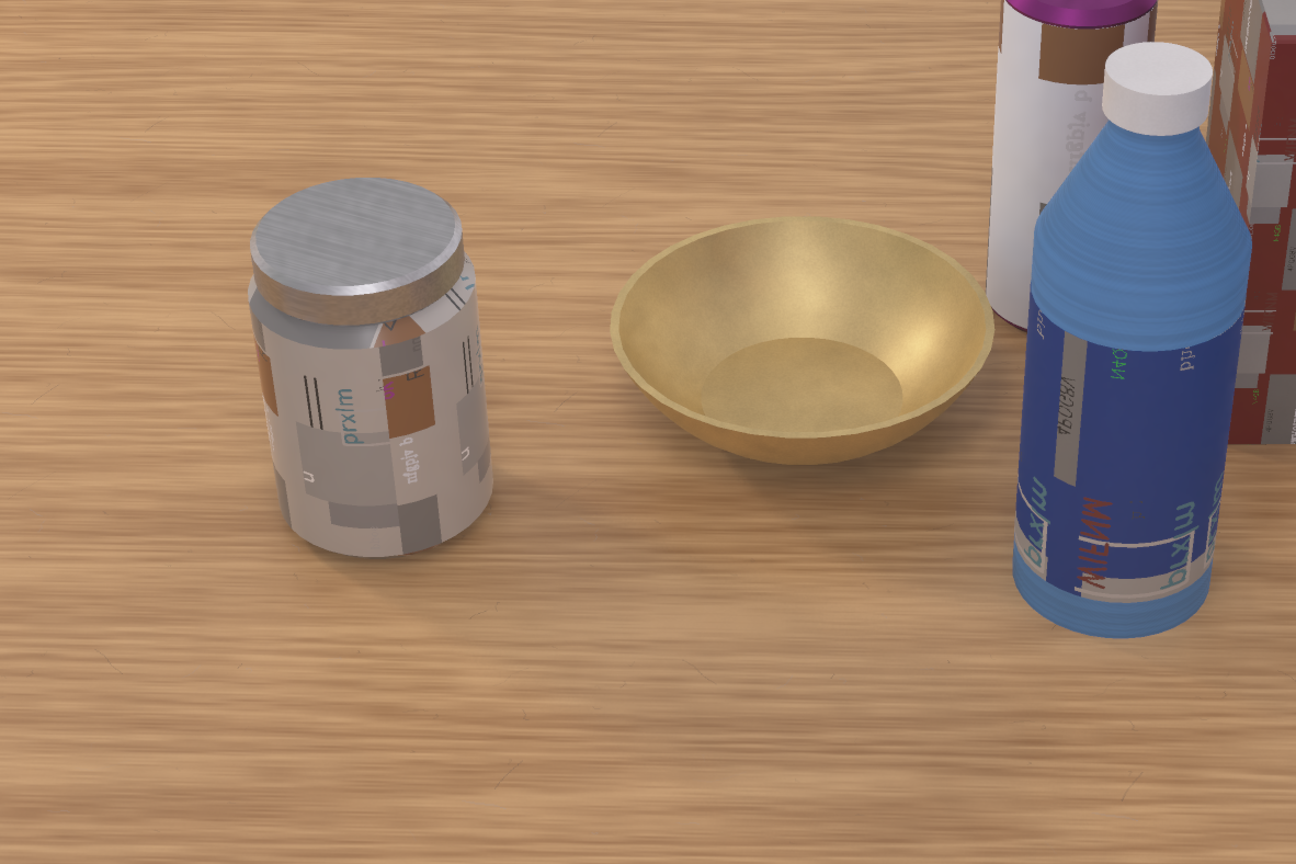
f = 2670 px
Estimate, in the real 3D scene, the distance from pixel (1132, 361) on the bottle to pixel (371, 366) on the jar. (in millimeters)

231 millimetres

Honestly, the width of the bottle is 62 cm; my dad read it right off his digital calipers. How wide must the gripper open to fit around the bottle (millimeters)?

It looks closer to 62 millimetres, so I'd double-check that 62 cm.

